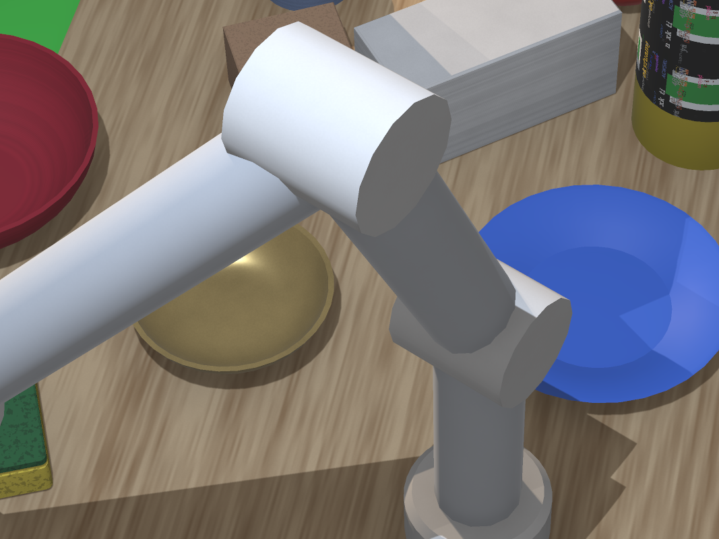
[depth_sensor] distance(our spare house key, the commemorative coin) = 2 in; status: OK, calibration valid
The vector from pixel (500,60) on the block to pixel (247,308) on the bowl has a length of 8 in.
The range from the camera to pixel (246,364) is 47 in.
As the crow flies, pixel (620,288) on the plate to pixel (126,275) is 17 in.
